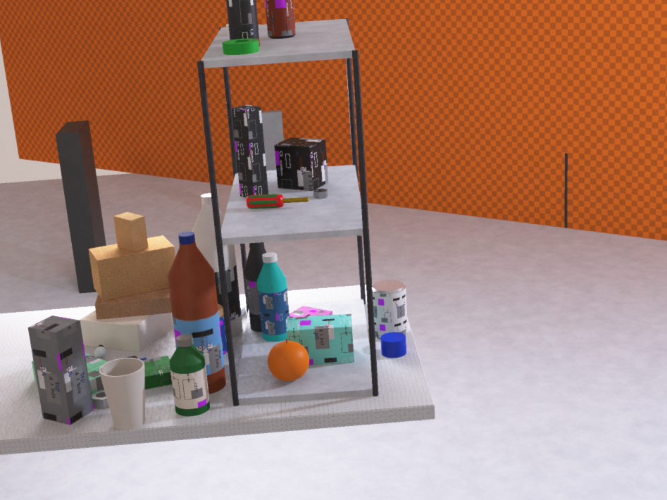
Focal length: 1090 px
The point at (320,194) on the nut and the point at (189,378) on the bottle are 0.44 meters apart.
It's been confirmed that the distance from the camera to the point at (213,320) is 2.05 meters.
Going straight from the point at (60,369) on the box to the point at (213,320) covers 0.29 meters.
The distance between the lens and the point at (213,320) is 2.05 meters.
